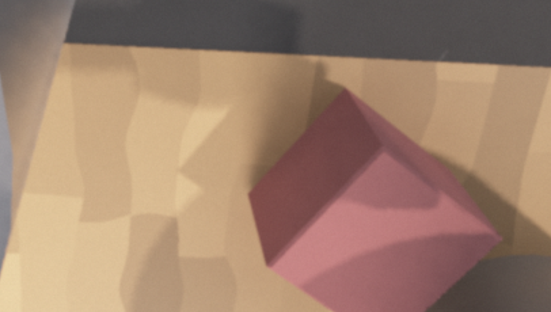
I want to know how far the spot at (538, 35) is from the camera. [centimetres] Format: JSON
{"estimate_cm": 17.1}
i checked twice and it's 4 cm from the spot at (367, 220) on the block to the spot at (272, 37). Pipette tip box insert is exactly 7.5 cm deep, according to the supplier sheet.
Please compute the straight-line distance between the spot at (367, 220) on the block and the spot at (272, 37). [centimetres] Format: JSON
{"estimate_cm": 4}
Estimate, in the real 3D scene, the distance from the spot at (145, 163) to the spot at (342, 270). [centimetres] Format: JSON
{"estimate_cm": 4.6}
